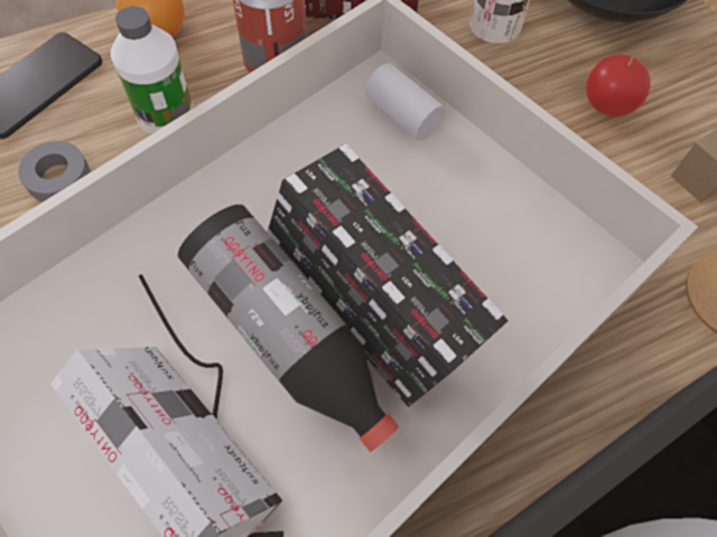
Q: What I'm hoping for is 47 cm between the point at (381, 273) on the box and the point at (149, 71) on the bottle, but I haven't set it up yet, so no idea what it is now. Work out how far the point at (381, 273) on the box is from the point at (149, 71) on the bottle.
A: Estimated: 32.2 cm.
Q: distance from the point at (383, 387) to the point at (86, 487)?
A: Just about 25.7 cm.
